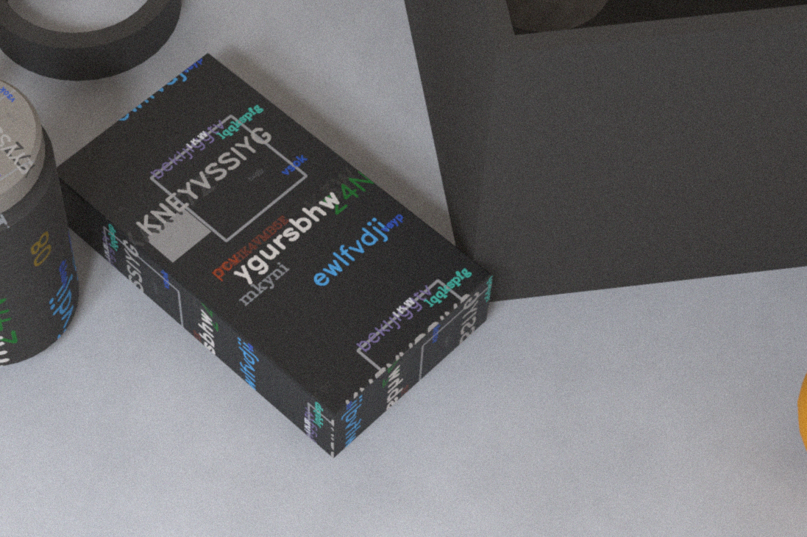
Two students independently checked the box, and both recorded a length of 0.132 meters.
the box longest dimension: 0.132 meters
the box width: 0.075 meters
